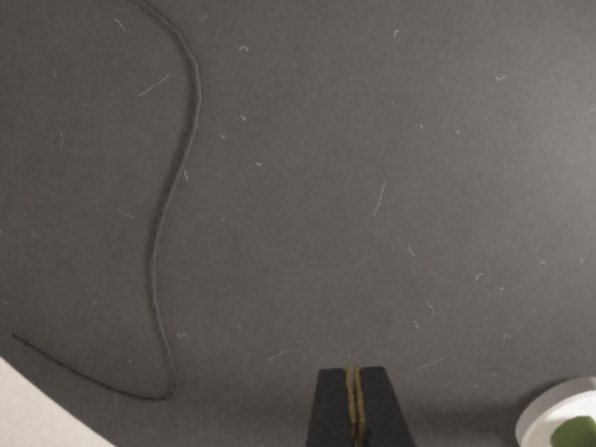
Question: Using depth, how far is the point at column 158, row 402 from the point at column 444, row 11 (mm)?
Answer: roughly 327 millimeters

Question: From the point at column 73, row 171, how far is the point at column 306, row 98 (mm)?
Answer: 145 millimeters

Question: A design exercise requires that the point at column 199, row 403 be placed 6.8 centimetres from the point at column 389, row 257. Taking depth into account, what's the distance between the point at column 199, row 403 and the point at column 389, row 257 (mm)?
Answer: About 184 millimeters apart.

